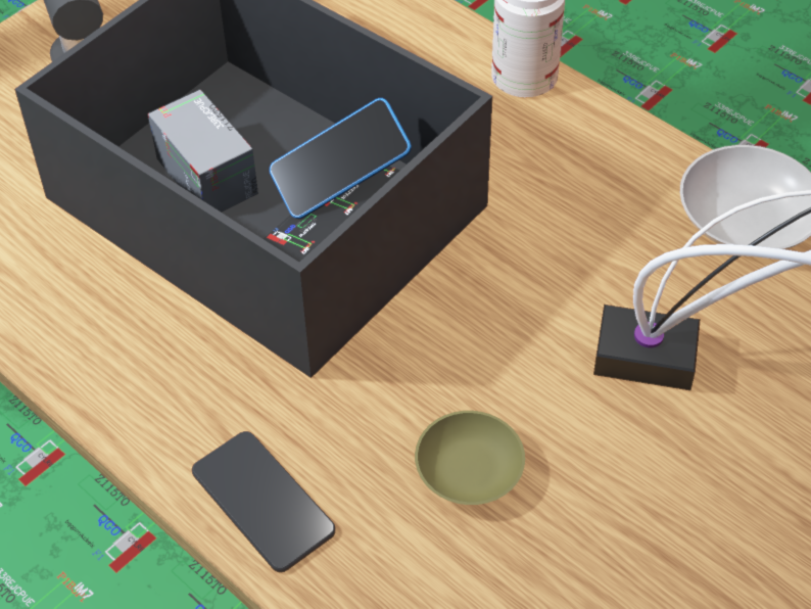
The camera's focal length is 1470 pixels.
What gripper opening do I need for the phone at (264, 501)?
roughly 0.07 metres
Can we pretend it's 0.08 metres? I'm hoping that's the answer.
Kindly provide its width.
roughly 0.07 metres
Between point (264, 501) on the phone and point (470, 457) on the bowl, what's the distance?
roughly 0.2 metres
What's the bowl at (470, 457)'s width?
roughly 0.1 metres
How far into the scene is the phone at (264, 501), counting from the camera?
roughly 1.39 metres
